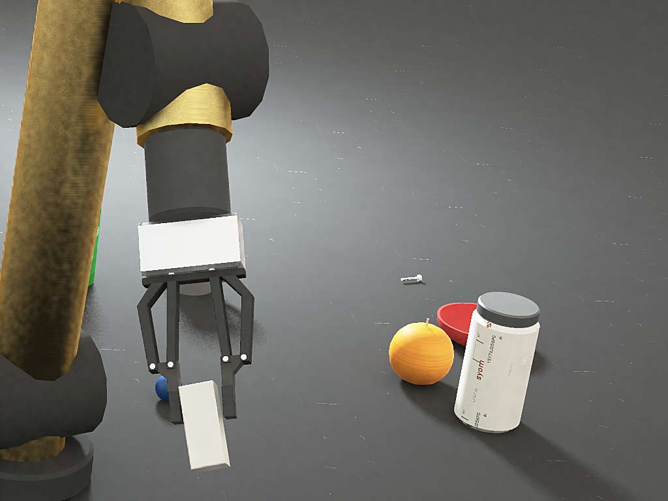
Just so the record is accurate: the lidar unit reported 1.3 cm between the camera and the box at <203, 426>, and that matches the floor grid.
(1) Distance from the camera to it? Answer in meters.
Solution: It looks closer to 1.3 metres, so I'd double-check that 1.3 cm.
